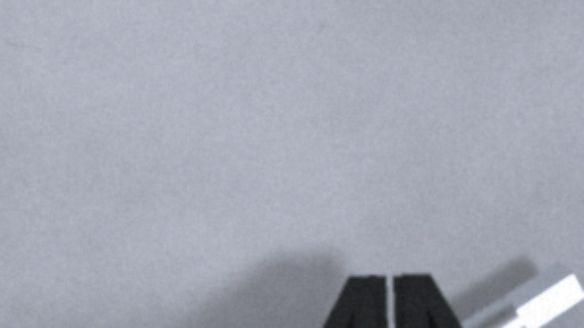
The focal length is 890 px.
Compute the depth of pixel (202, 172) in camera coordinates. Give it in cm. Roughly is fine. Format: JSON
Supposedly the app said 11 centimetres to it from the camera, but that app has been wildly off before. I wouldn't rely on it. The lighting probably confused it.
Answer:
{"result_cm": 13}
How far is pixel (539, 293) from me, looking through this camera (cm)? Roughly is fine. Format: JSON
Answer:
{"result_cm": 12}
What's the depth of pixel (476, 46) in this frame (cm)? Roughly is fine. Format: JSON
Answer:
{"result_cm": 13}
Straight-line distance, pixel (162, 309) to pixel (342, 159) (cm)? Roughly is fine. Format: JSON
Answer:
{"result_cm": 3}
